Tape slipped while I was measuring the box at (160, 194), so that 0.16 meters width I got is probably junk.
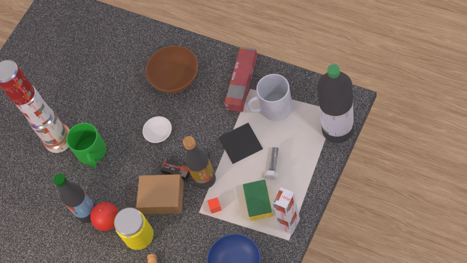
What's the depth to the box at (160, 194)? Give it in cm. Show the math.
Real size ≈ 12.2 cm
Edge pixels: (137, 194), (183, 193)
Size in the image = √((183 - 137)² + (194 - 193)²) = 46 px
Focal length ≈ 790 px
Depth = focal length × real size / size in the image = 790 × 12.2 / 46 = 209.5 cm
